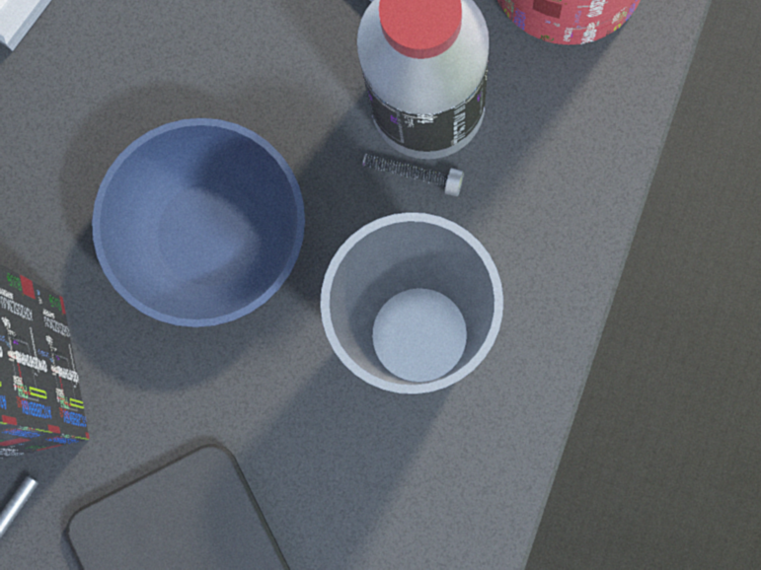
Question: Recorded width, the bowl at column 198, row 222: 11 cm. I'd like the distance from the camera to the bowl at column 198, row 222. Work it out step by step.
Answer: Actual size ≈ 11.0 cm (given)
Edge pixels: (123, 297), (272, 147)
Size in the image = √((272 − 123)² + (297 − 147)²) = 211 px
Focal length ≈ 1610 px
Depth = focal length × actual size / size in the image = 1610 × 11.0 / 211 = 83.9 cm
